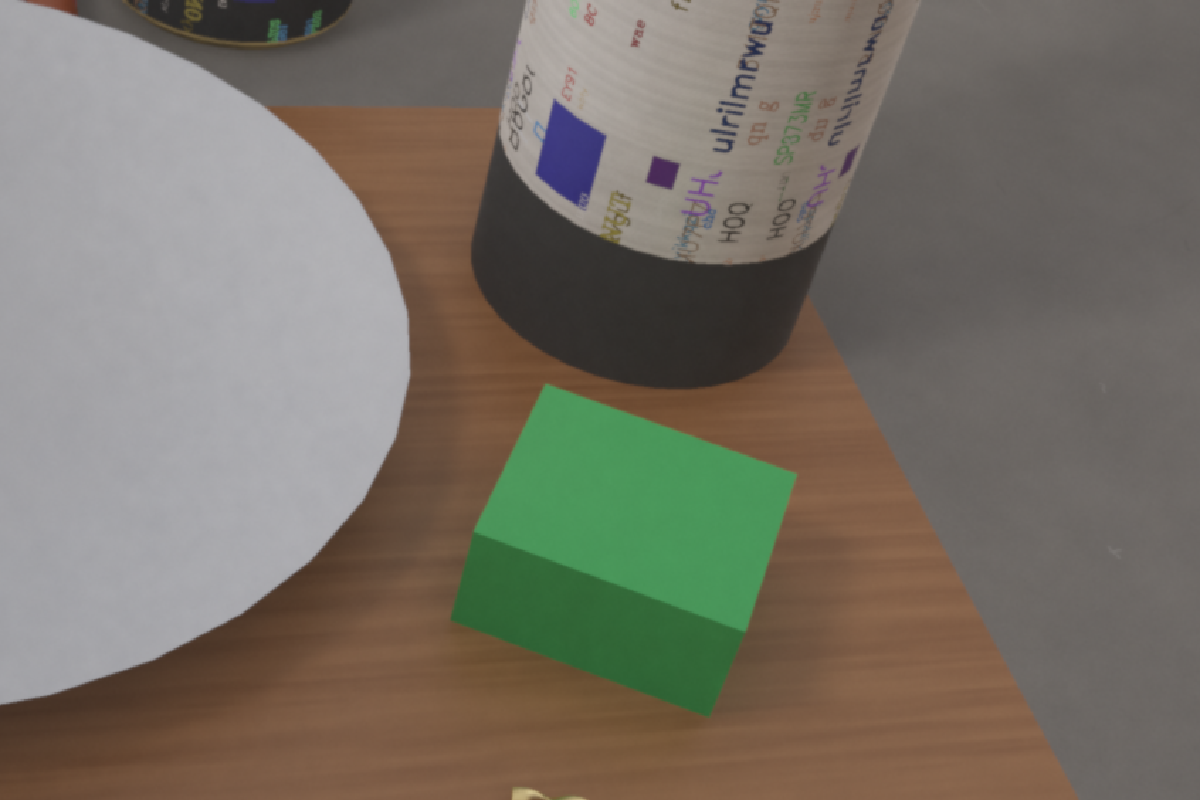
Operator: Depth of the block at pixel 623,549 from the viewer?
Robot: 436 millimetres
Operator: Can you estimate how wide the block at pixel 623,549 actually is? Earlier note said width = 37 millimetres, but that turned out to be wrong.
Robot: 59 millimetres
